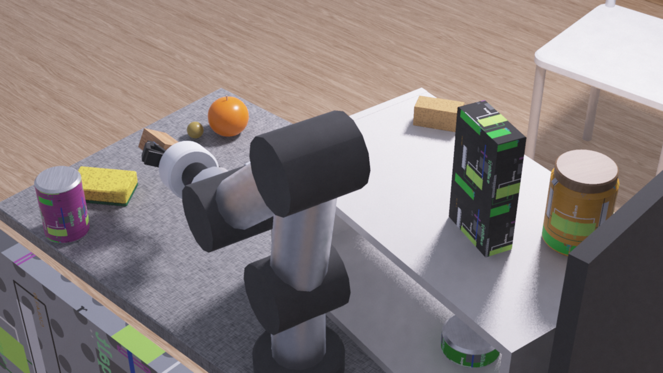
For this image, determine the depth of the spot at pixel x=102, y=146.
3.21m.
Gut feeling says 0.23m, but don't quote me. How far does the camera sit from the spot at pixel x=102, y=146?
Somewhere near 3.21m.
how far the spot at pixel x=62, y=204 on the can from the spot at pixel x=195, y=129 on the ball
Around 0.36m.
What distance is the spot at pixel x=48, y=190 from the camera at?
I'd estimate 1.63m.
